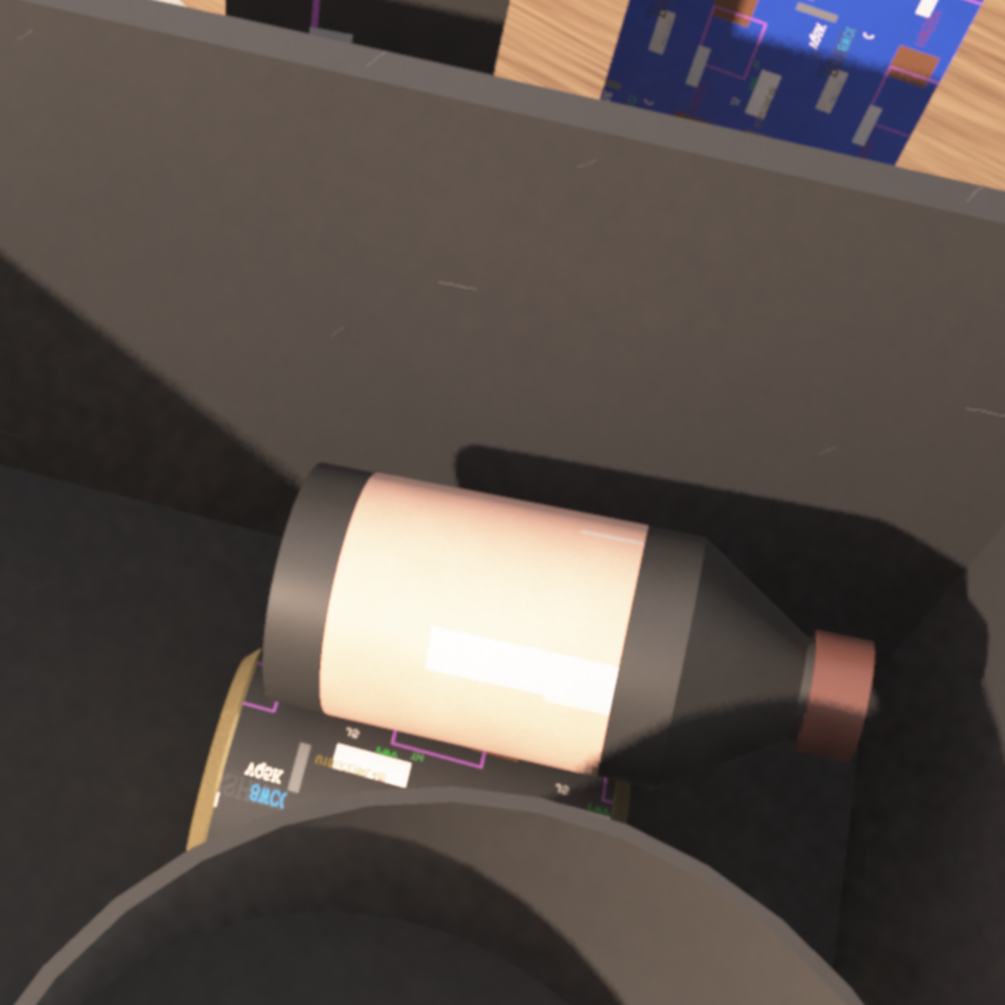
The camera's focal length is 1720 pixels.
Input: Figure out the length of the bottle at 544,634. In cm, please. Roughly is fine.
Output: close to 14 cm
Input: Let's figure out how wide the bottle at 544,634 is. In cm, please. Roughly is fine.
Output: About 6 cm across.
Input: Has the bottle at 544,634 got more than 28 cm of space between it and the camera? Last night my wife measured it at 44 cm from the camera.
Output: Yes
